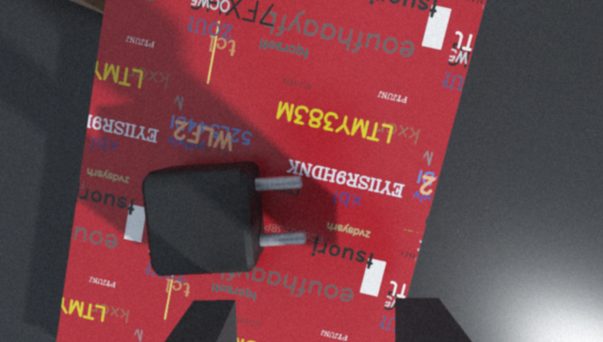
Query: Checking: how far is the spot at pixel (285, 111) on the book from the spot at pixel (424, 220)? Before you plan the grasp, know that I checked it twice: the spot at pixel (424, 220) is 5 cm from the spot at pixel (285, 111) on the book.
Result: 5 cm
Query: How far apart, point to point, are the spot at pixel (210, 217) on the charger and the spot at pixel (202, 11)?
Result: about 6 cm
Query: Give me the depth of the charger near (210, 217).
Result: about 8 cm
